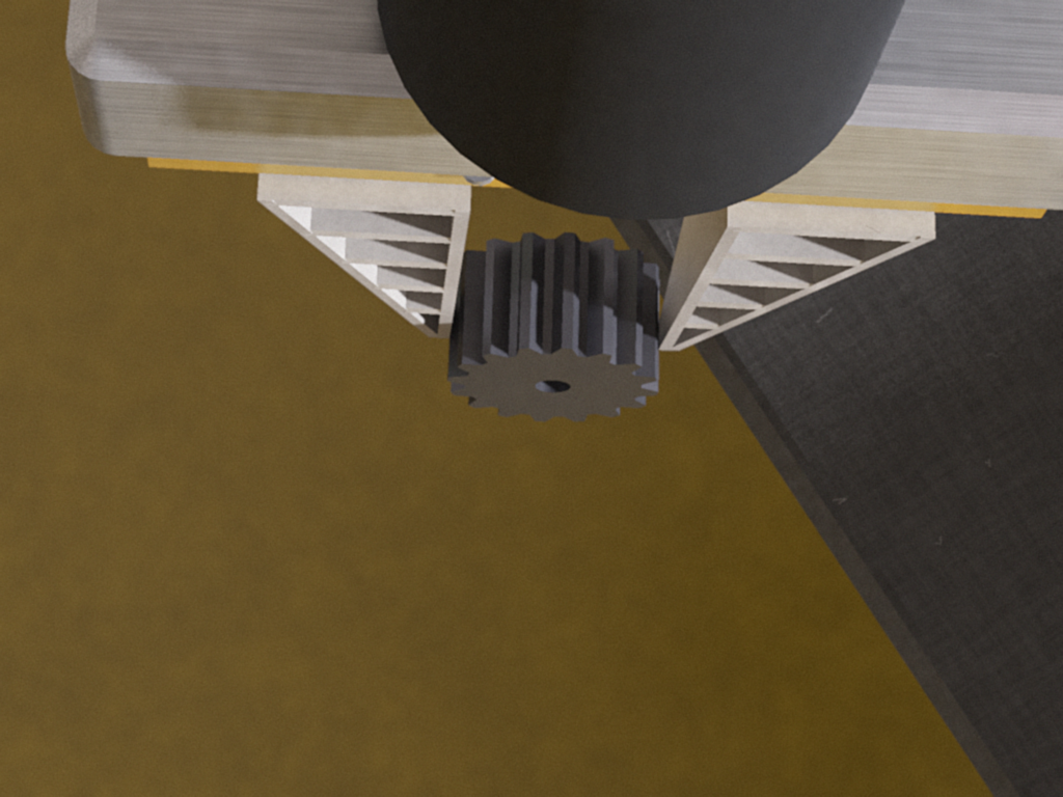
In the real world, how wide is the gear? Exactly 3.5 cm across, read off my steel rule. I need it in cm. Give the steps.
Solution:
Physical size = 3.5 cm, as given
There's nothing to calculate: the width is 3.5 cm.
